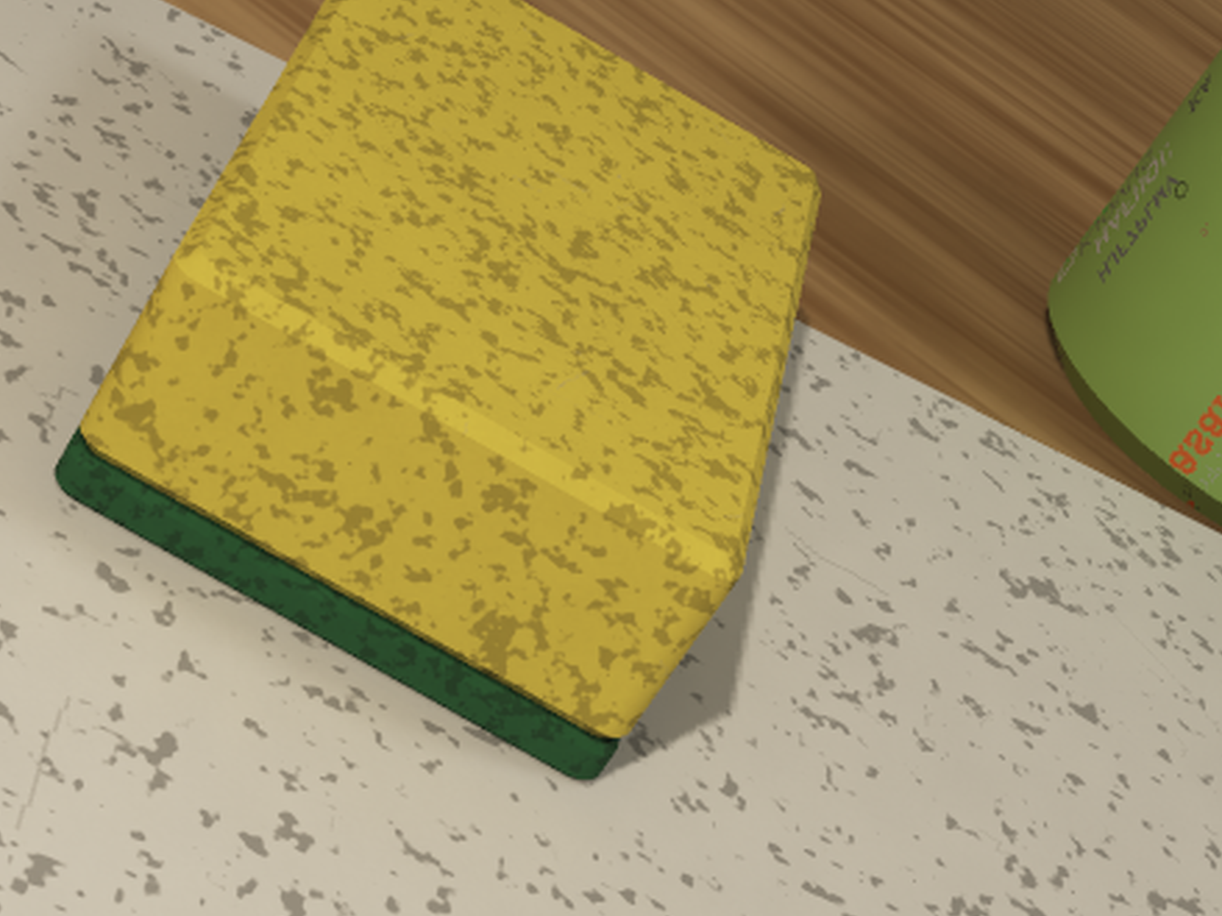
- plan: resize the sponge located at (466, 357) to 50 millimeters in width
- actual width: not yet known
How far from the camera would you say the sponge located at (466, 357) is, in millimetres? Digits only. 370
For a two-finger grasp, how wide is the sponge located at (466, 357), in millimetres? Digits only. 69
